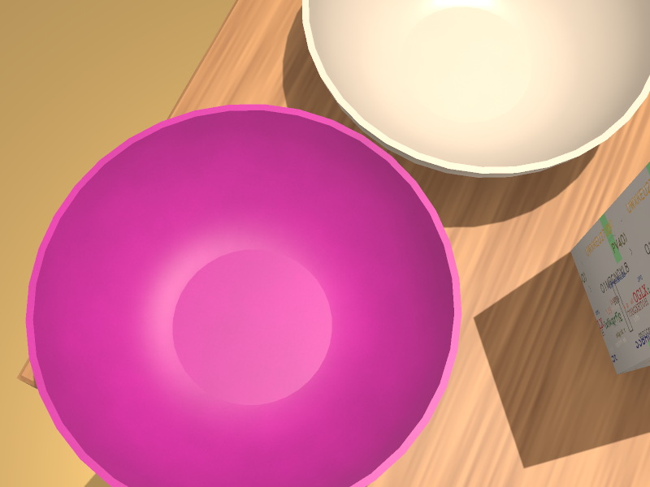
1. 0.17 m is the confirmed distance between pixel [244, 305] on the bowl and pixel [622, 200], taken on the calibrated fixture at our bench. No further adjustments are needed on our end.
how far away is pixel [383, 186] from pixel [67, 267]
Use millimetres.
140 mm
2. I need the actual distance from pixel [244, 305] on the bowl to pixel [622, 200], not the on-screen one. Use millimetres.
170 mm
